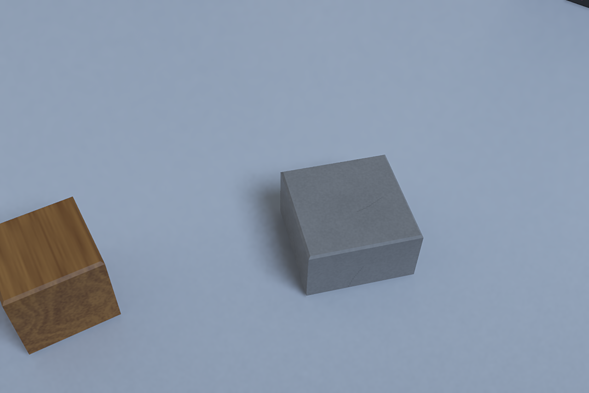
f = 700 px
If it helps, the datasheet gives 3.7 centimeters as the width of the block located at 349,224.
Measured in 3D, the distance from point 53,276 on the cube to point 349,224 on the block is 8 centimeters.
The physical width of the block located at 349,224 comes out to 3.7 centimeters.
